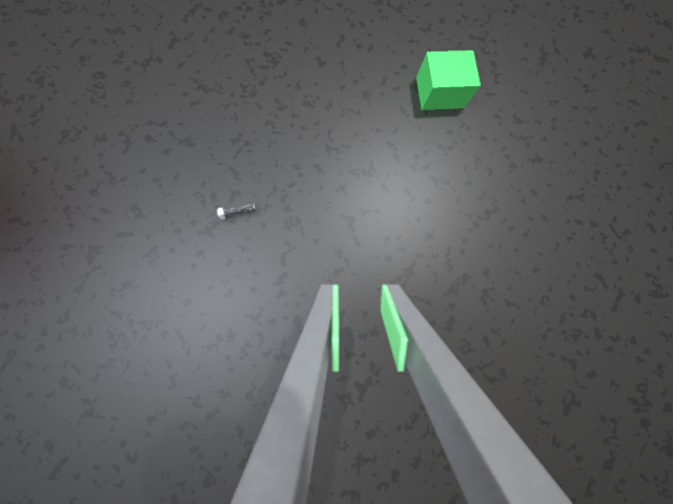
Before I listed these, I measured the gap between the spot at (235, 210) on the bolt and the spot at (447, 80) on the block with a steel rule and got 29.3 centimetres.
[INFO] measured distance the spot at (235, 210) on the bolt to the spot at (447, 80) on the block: 29.3 centimetres.
